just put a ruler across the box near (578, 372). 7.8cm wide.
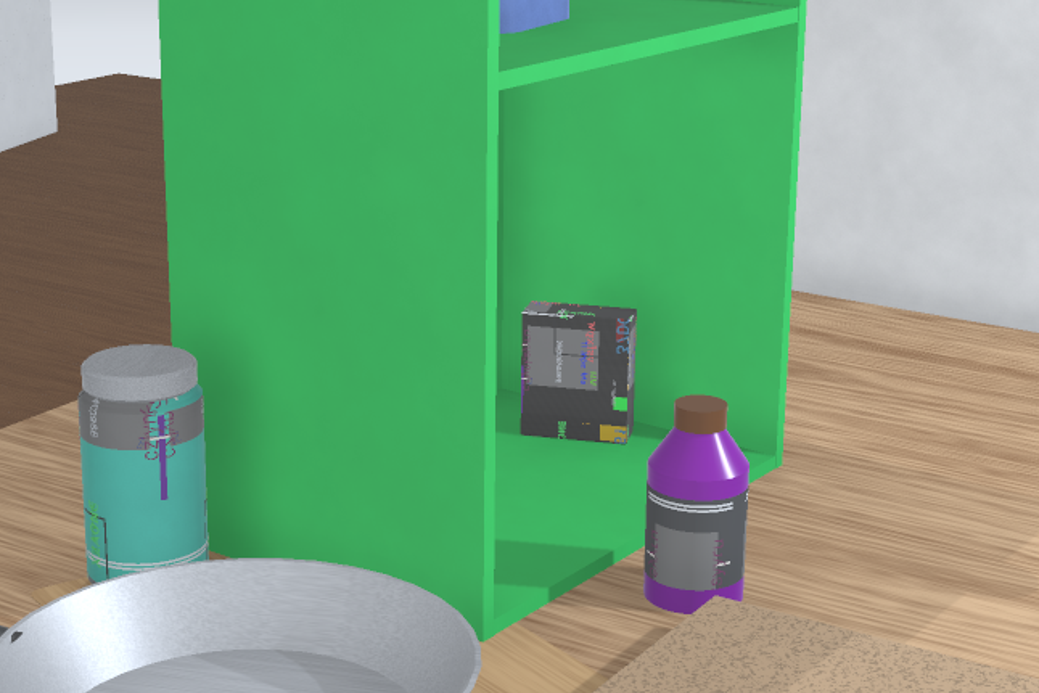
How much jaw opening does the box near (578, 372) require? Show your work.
True size = 7.8 cm (as stated)
No estimate is needed, so the answer is 7.8 cm.
